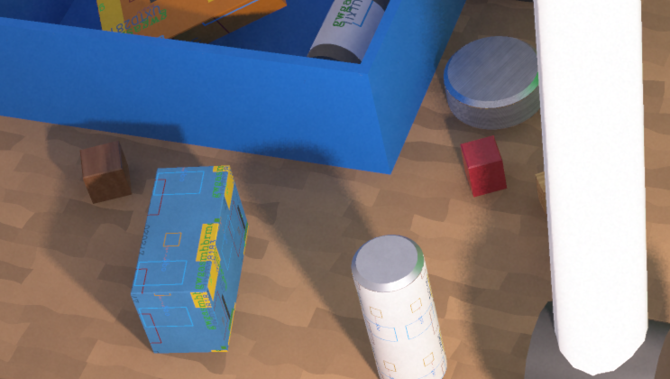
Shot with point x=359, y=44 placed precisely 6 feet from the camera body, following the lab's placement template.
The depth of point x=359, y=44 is 6 feet.
